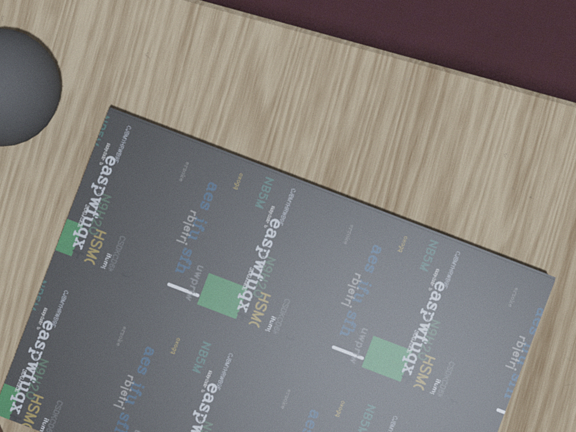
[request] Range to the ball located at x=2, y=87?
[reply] roughly 19.3 inches
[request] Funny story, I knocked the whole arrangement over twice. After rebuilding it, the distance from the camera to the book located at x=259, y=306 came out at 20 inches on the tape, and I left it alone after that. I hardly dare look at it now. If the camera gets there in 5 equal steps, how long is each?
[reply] 4 inches
